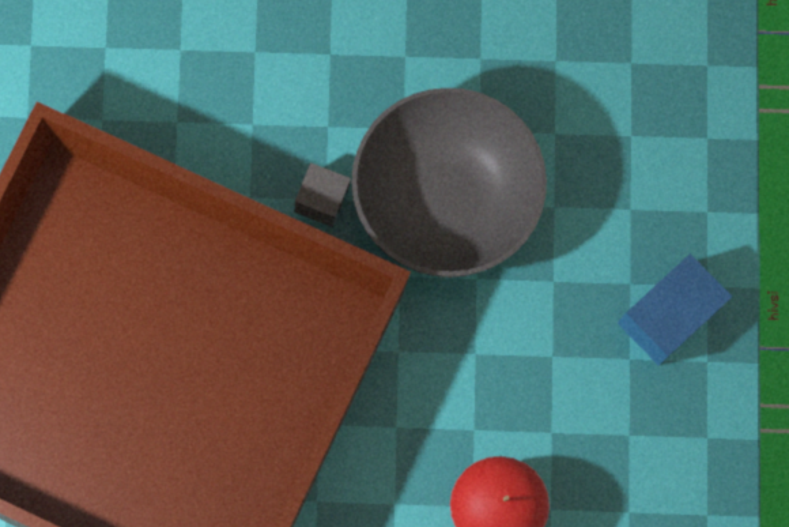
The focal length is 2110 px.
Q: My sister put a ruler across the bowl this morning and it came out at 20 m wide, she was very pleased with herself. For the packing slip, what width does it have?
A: About 0.12 m, going by the photo. Is 20 m a typo?
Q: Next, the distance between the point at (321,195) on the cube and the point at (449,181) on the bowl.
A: 0.09 m.
